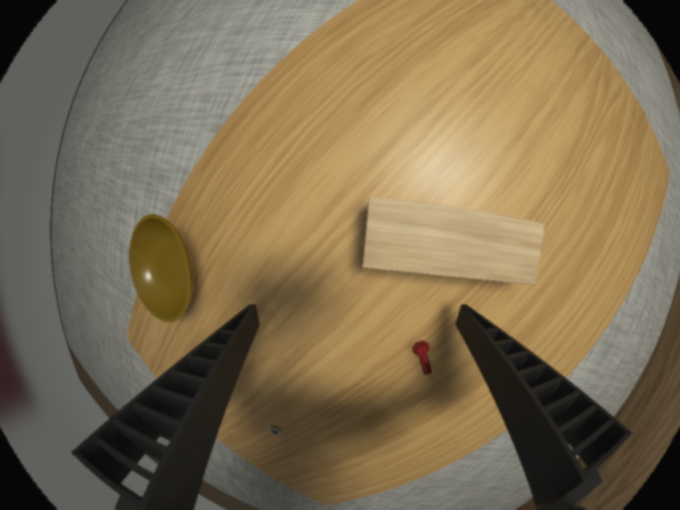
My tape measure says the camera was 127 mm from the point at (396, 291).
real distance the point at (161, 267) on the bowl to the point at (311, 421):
170 mm
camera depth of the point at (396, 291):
127 mm
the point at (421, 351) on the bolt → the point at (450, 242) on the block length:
64 mm
